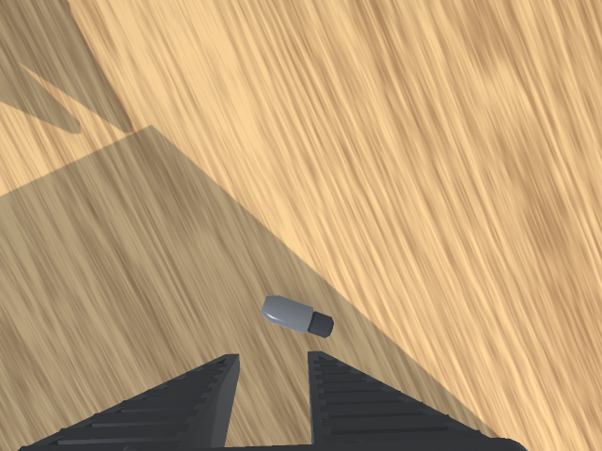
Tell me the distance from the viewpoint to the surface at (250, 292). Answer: ~20.8 cm
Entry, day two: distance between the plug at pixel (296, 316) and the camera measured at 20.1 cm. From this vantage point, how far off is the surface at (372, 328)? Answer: ~21.8 cm
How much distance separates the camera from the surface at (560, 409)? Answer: ~22.3 cm
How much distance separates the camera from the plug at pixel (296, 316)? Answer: 20.1 cm
